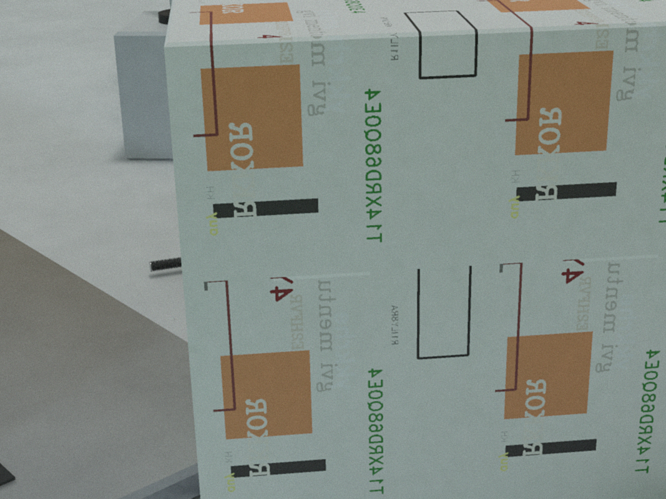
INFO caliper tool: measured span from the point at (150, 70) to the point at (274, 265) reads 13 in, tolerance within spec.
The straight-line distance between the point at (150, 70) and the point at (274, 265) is 13 in.
